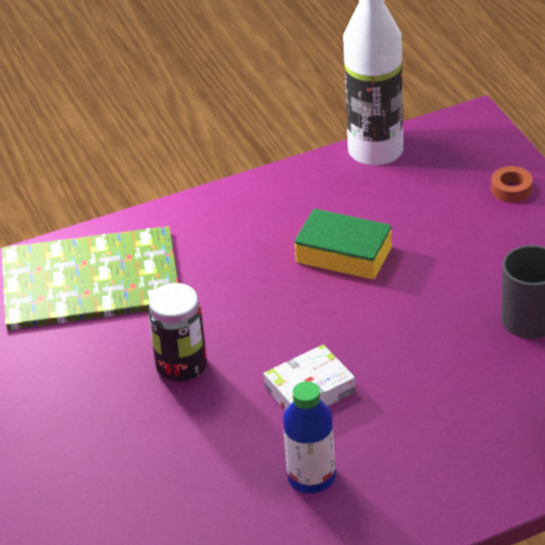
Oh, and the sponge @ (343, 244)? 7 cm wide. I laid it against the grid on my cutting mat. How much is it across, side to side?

7 cm

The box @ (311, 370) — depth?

about 202 cm

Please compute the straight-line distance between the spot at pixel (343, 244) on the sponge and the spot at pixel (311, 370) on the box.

about 20 cm

